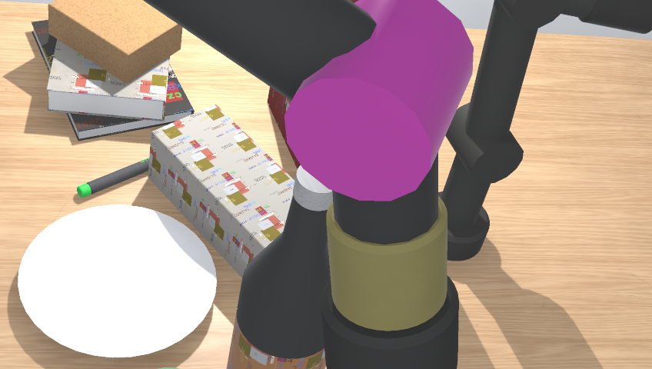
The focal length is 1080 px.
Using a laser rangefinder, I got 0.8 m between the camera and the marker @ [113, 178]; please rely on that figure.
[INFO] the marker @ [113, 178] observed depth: 0.8 m
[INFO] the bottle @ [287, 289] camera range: 0.56 m
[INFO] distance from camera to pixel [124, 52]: 0.82 m
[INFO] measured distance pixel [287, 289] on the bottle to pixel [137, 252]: 0.23 m
